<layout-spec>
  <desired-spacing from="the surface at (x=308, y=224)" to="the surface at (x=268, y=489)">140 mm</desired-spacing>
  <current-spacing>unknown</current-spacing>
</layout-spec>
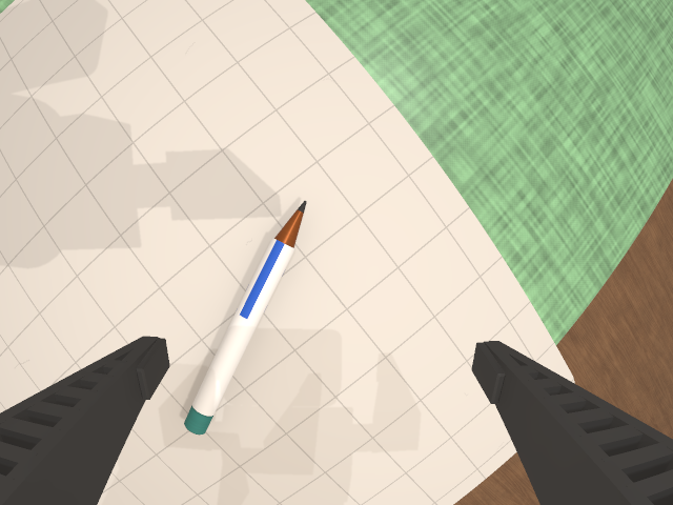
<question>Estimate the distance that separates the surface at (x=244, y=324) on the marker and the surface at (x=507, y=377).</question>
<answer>Around 144 mm</answer>
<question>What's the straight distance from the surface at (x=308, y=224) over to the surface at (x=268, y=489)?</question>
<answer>Around 156 mm</answer>
